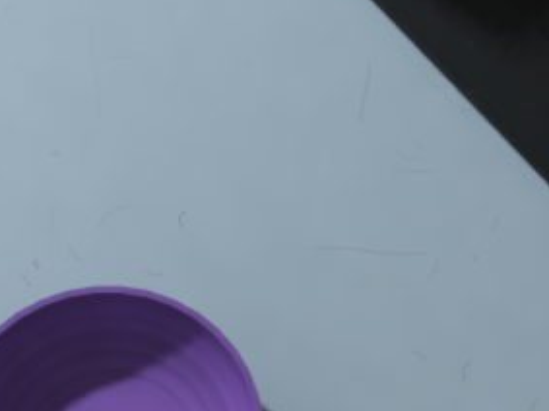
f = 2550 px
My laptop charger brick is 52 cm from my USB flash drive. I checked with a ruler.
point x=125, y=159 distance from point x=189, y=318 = 9.6 cm
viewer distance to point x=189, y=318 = 106.7 cm
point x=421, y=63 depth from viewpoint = 114.4 cm
